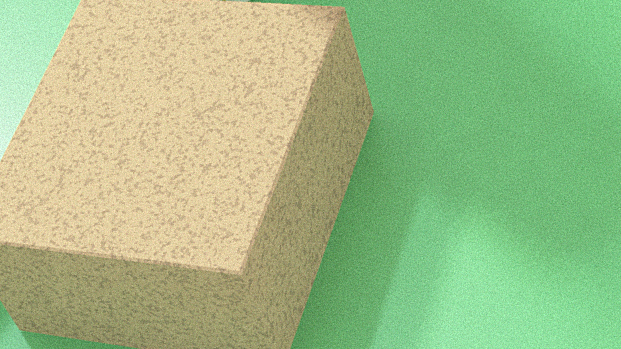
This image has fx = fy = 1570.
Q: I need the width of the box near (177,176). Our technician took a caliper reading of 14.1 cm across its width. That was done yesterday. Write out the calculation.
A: True span = 14.1 cm (given)
Answer: 14.1 cm
